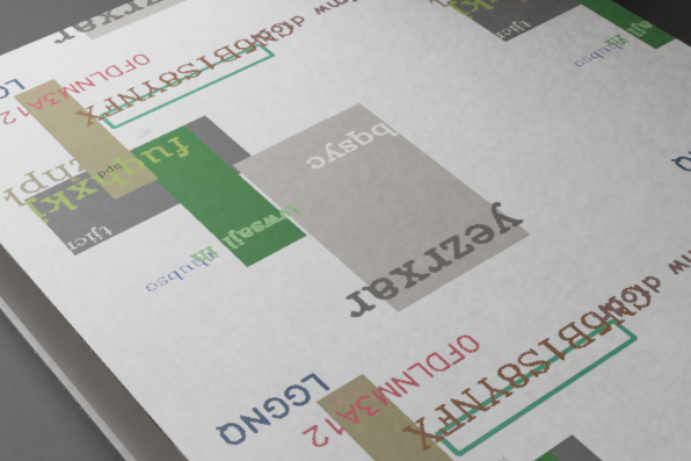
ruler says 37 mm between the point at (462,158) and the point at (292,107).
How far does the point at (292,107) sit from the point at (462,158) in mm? 37 mm
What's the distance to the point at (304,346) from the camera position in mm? roughly 227 mm
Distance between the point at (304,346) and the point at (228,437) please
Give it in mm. roughly 22 mm
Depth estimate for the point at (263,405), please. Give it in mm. roughly 217 mm
